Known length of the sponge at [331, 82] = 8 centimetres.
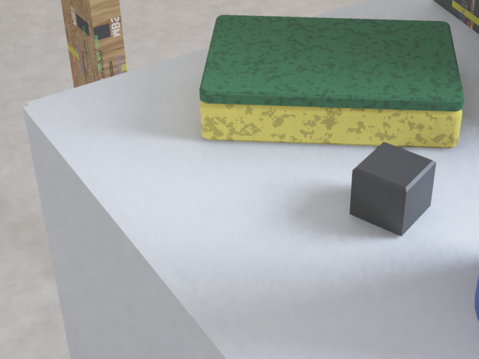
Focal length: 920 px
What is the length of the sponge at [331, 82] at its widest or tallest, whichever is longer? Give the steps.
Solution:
Physical span = 8.0 cm, as given
There's nothing to calculate: the length is 8.0 cm.
